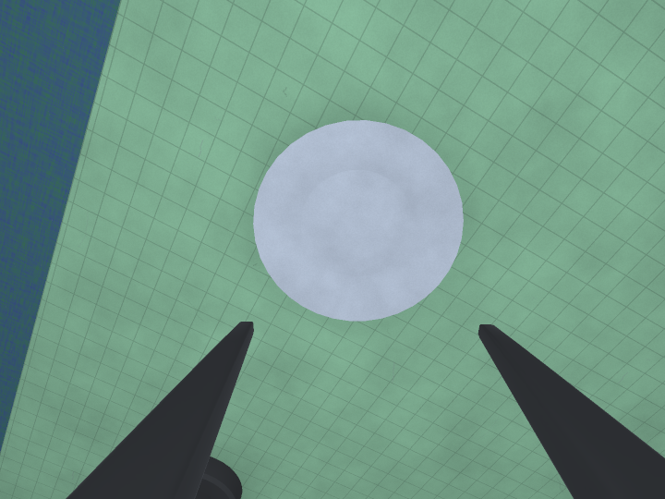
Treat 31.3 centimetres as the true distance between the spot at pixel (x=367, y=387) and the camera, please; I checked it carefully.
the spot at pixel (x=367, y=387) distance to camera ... 31.3 centimetres
